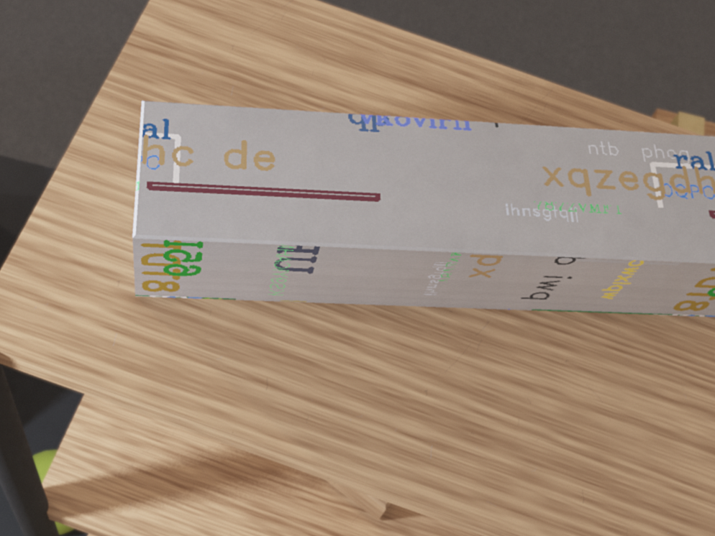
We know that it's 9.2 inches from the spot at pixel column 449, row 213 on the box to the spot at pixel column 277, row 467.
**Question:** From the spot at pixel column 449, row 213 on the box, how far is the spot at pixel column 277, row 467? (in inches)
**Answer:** 9.2 inches

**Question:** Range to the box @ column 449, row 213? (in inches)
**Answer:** 12.6 inches

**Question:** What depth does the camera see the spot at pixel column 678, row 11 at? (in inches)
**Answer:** 93 inches

